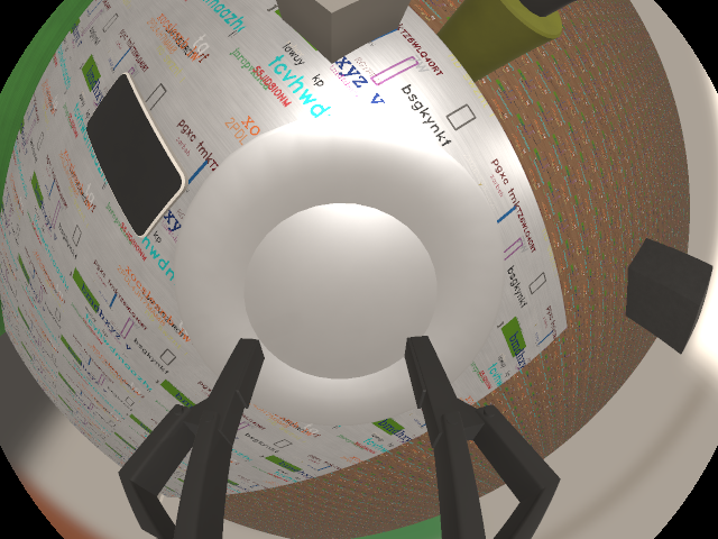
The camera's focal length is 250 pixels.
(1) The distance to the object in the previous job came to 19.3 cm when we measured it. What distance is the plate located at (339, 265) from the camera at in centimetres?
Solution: 17.2 cm
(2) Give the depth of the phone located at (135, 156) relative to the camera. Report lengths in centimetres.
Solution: 12.2 cm
